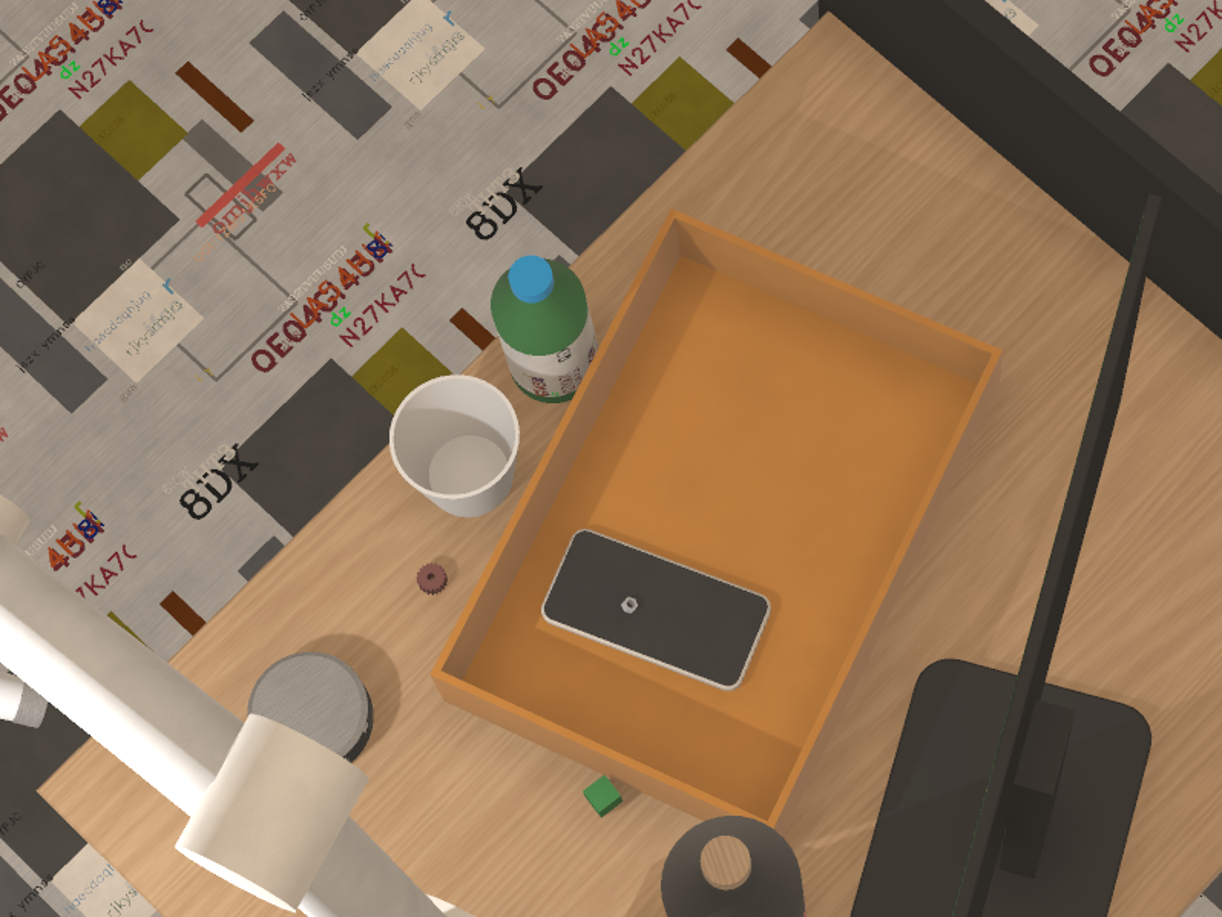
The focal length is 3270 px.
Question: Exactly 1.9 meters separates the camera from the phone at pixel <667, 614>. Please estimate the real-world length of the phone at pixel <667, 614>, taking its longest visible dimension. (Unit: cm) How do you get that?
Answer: Depth = 190.0 cm, as given
Opposite edges: (556, 571), (754, 646)
Span in pixels = √((754 - 556)² + (646 - 571)²) = 212 px
True span = depth × span in pixels / focal length = 190.0 × 212 / 3270 = 12.3 cm
